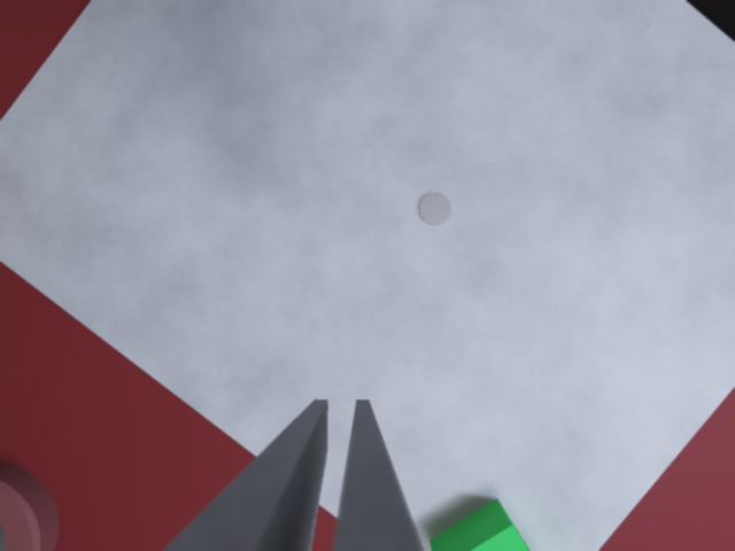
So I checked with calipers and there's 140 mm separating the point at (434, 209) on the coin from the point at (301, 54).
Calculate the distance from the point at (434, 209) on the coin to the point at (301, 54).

140 mm

